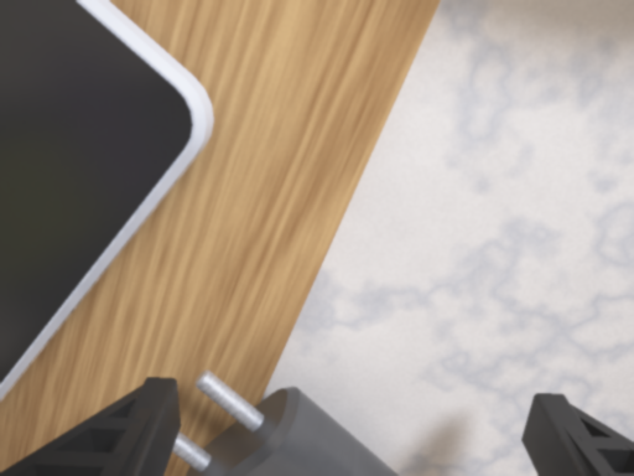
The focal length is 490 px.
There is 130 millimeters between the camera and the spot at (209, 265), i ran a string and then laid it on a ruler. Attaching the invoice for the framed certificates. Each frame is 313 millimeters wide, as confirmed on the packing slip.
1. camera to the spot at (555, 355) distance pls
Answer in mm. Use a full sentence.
The spot at (555, 355) is at a depth of 135 millimeters.
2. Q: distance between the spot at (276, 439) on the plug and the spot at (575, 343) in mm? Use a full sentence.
Going straight from the spot at (276, 439) on the plug to the spot at (575, 343) covers 84 millimeters.
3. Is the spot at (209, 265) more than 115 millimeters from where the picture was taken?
yes
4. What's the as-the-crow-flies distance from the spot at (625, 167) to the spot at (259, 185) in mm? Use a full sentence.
Between the spot at (625, 167) and the spot at (259, 185), the distance is 87 millimeters.
